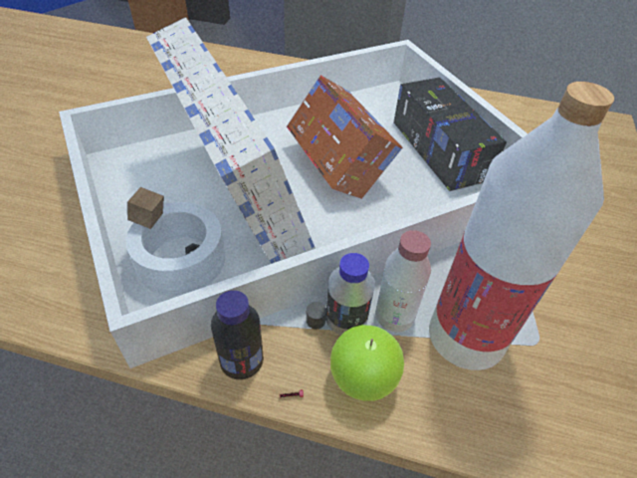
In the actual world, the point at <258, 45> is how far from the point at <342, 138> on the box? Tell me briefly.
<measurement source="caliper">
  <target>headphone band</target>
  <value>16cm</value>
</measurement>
Somewhere around 199.4cm.

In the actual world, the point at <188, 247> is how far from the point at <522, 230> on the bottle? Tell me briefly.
Looks like 40.2cm.

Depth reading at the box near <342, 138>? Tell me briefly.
Roughly 65.4cm from the viewpoint.

